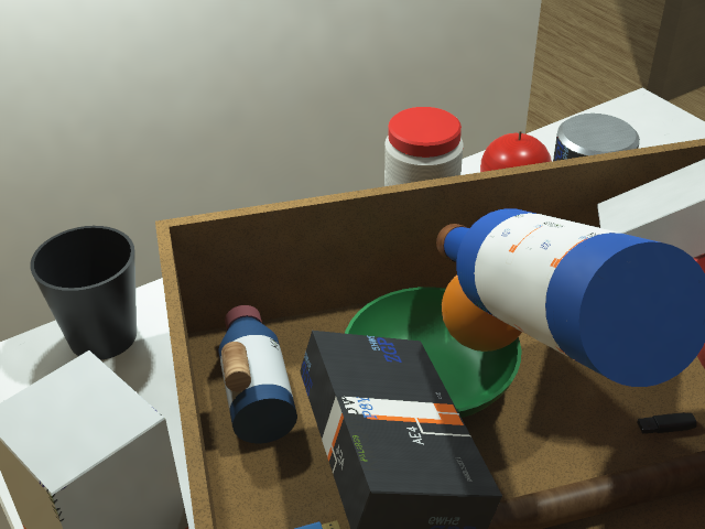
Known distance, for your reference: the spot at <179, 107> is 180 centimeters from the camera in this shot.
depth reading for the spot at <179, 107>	180 centimeters
